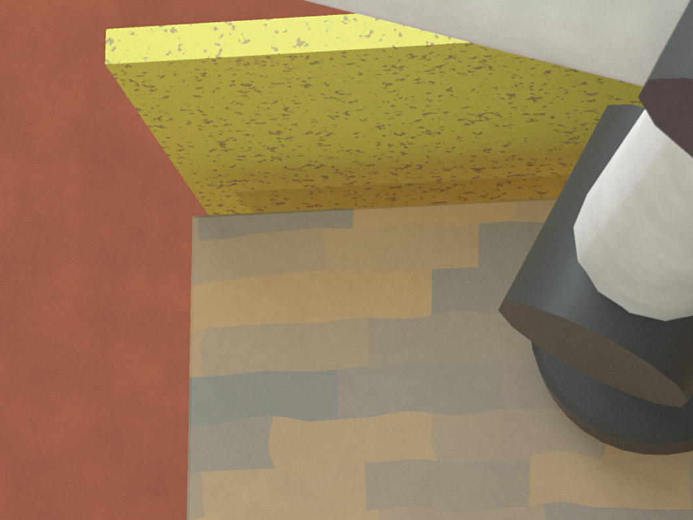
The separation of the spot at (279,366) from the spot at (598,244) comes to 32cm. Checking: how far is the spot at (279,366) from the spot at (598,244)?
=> 32cm
